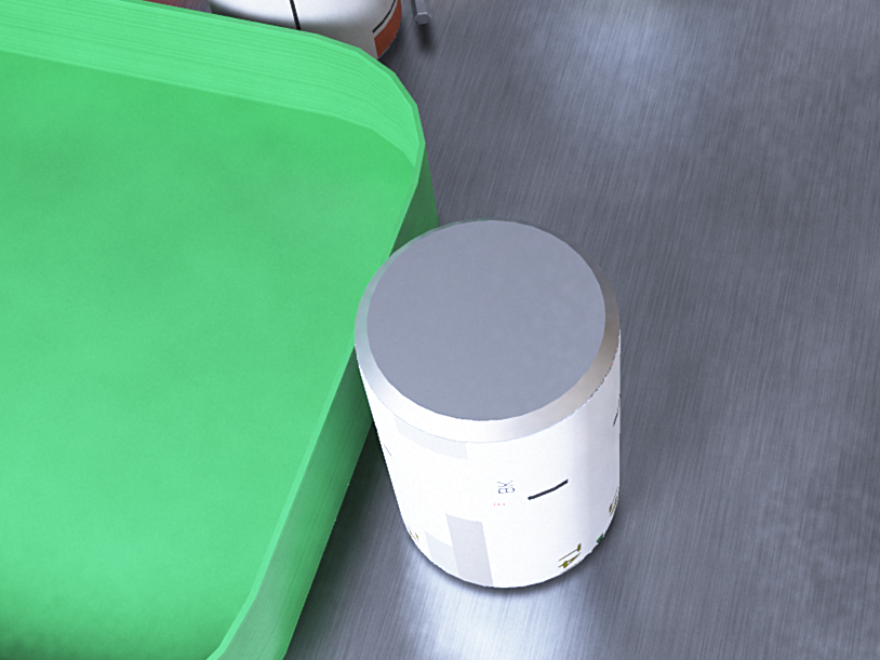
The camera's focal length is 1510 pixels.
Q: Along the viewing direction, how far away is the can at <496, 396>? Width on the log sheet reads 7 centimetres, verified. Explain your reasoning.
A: Physical span ~ 7.0 cm, as given
Opposite edges: (370, 402), (618, 402)
Span in pixels = 618 - 370 = 248 px
Distance from the camera = focal length * physical span / span in pixels = 1510 * 7.0 / 248 = 42.6 cm
